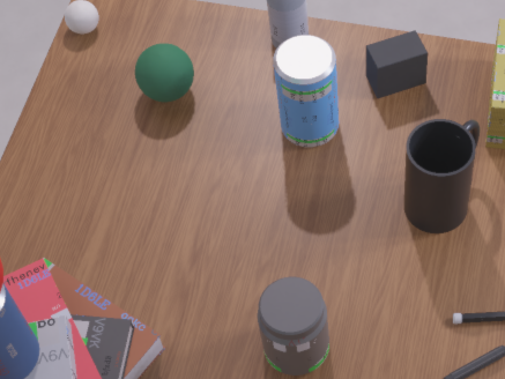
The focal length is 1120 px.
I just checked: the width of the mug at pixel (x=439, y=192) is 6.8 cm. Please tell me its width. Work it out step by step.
True size: about 6.8 cm (your figure)
There's nothing to calculate: the width is 6.8 cm.
